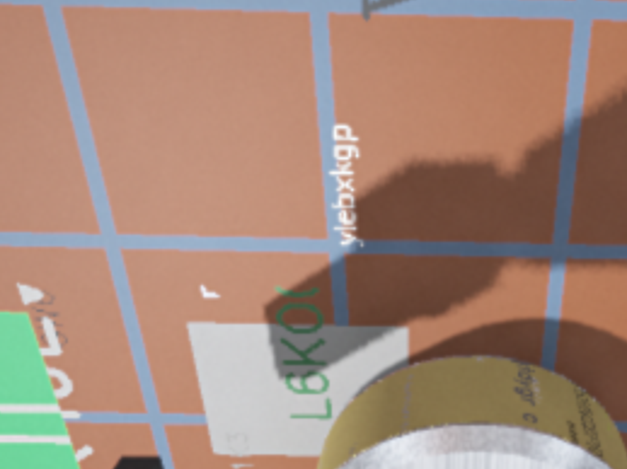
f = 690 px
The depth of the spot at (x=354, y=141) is 0.152 m.
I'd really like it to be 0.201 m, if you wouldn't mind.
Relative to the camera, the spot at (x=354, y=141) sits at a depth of 0.152 m.
